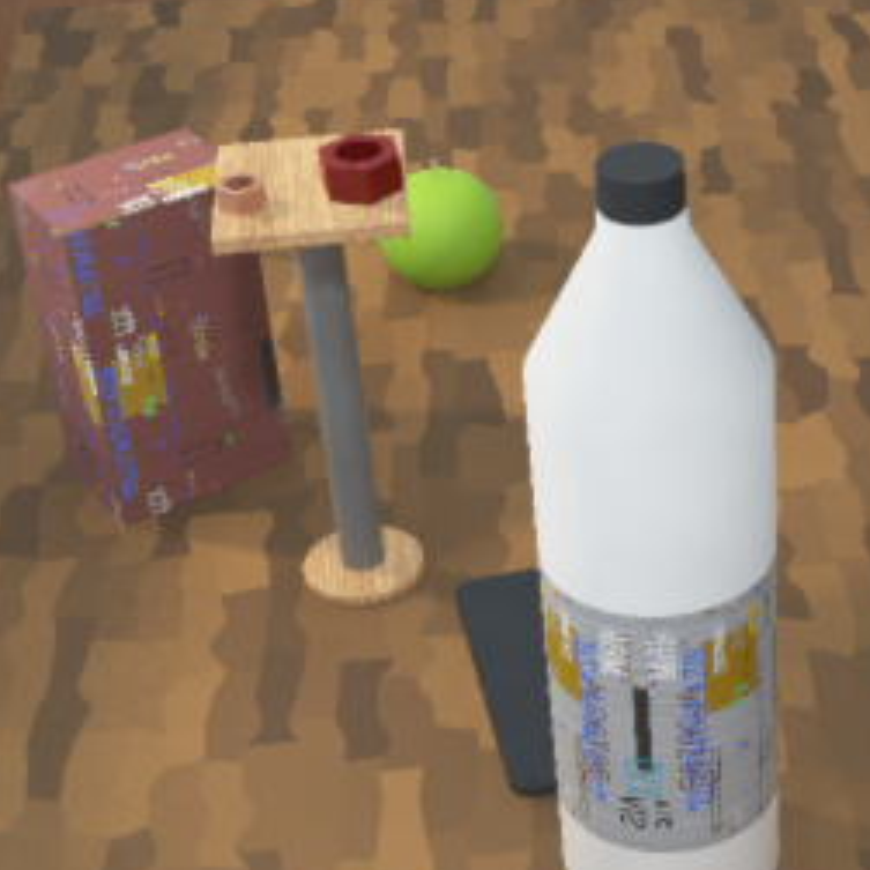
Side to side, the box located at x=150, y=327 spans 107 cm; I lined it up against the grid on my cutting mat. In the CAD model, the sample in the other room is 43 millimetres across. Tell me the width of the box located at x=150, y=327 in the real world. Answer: Roughly 107 millimetres. The 107 cm figure must have the wrong number or unit.
